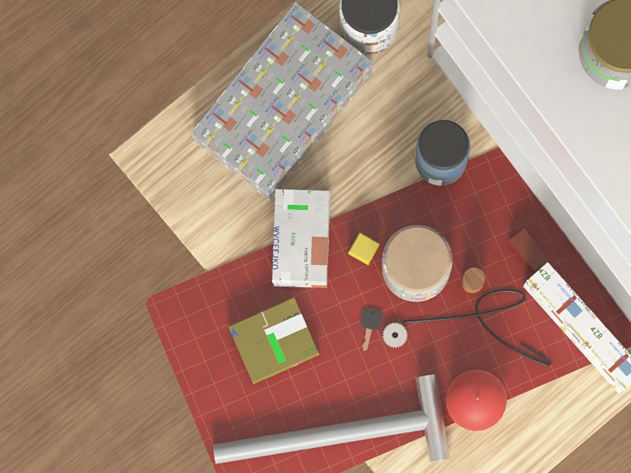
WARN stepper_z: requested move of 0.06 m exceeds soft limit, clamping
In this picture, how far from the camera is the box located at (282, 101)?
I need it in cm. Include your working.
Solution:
Real size ≈ 22.1 cm
Opposite edges: (229, 168), (336, 33)
Size in the image = √((336 − 229)² + (168 − 33)²) = 172 px
Focal length ≈ 2800 px
Distance = focal length × real size / size in the image = 2800 × 22.1 / 172 = 359.8 cm
